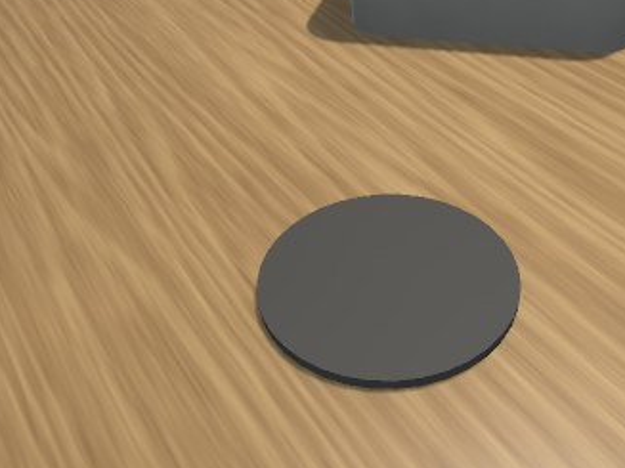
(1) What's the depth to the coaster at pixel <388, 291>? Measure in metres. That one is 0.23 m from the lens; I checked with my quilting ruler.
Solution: 0.23 m.
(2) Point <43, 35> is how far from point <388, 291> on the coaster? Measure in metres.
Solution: ~0.275 m.
